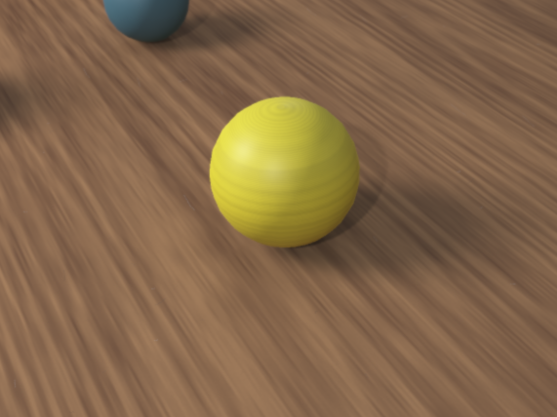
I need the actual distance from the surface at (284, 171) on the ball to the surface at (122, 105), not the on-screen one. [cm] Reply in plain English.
Measured in 3D, the distance from the surface at (284, 171) on the ball to the surface at (122, 105) is 19 cm.

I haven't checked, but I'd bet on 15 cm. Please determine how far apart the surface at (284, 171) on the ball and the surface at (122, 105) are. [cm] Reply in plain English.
The surface at (284, 171) on the ball and the surface at (122, 105) are 19 cm apart.

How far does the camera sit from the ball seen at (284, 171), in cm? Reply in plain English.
The distance between the lens and the ball seen at (284, 171) is 33 cm.

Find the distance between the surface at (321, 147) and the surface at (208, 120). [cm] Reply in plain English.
In the real scene, the surface at (321, 147) and the surface at (208, 120) are separated by 15 cm, point to point.

